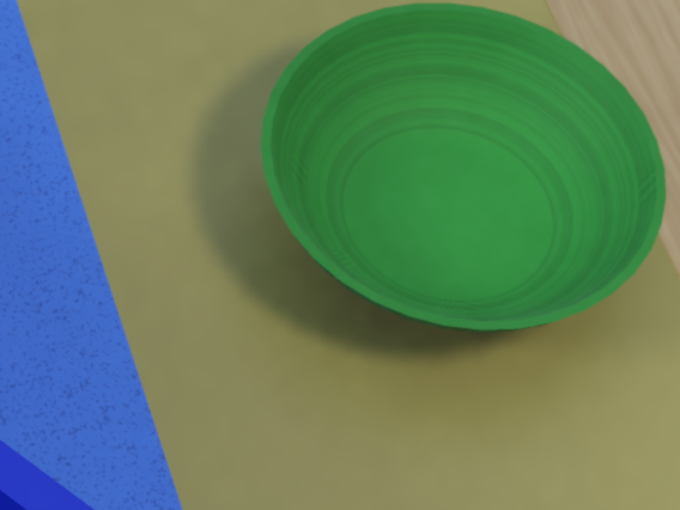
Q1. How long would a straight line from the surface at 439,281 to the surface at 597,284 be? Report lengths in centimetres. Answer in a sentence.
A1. The surface at 439,281 and the surface at 597,284 are 4.9 centimetres apart.

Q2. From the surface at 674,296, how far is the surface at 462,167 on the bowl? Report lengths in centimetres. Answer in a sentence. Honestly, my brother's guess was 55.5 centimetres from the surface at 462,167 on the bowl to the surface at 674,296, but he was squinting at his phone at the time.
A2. The distance from the surface at 462,167 on the bowl to the surface at 674,296 is 7.8 centimetres.

